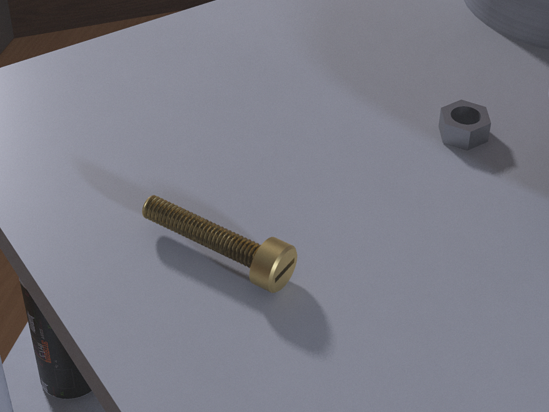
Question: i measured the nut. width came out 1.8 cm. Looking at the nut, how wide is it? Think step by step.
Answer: Real size ≈ 1.8 cm (your figure)
Answer: 1.8 cm
